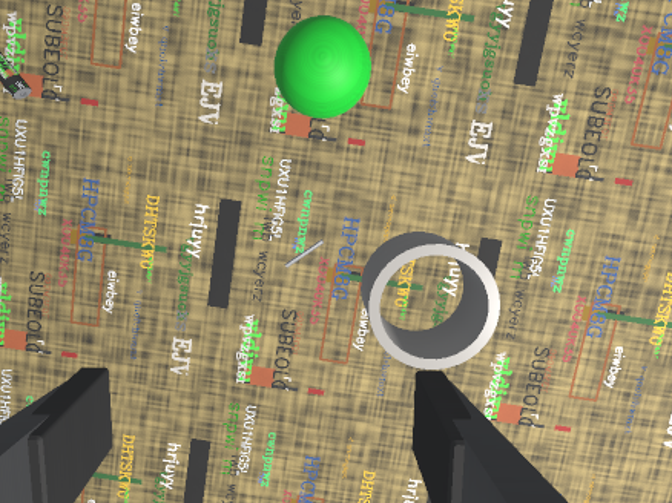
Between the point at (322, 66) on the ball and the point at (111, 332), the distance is 276 mm.
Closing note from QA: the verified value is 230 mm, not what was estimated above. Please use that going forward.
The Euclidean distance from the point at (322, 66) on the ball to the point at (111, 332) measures 230 mm.
